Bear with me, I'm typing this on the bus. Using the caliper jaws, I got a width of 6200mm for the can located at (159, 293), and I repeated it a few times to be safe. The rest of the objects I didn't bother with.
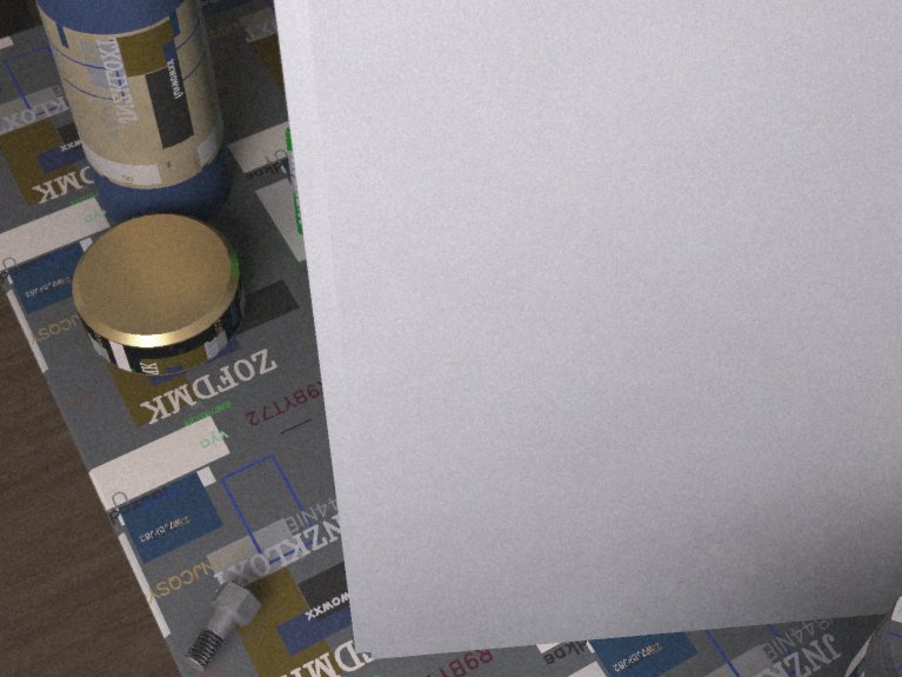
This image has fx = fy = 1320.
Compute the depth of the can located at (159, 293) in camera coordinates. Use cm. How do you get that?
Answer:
6200mm can't be right, so I'll go by the picture.
Actual size ≈ 8.2 cm
Edges: (79, 314), (240, 274)
Size in pixels = √((240 − 79)² + (314 − 274)²) = 166 px
Distance from the camera = focal length × actual size / size in pixels = 1320 × 8.2 / 166 = 65.2 cm
